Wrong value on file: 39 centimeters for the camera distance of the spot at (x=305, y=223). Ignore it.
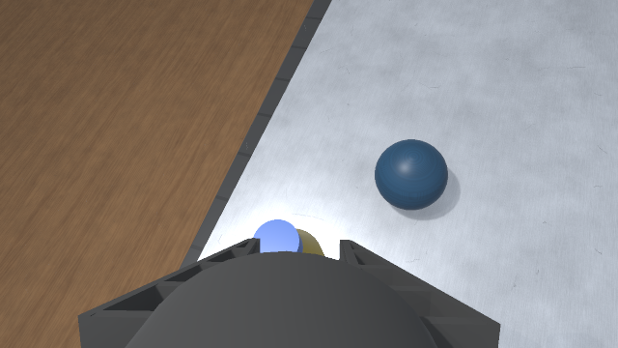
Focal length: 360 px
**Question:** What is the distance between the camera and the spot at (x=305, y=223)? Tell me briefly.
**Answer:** Roughly 37 centimeters.

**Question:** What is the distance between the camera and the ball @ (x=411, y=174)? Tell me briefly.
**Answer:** Depth: 31 centimeters.

